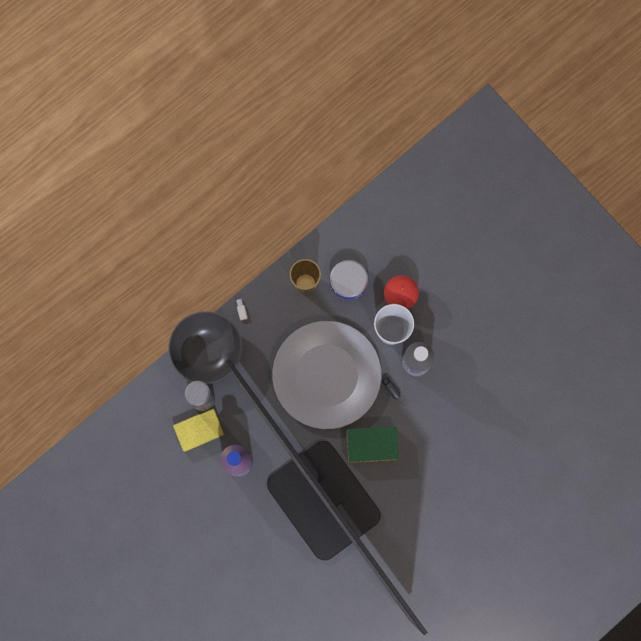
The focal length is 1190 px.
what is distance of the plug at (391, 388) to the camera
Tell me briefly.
Approximately 2.62 m.
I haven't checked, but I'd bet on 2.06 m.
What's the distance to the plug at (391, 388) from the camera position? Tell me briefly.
Estimated at 2.62 m.
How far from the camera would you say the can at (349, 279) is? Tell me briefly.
I'd say 2.65 m.
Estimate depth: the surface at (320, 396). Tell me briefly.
Roughly 2.63 m.
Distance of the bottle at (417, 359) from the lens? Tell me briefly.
Somewhere near 2.51 m.
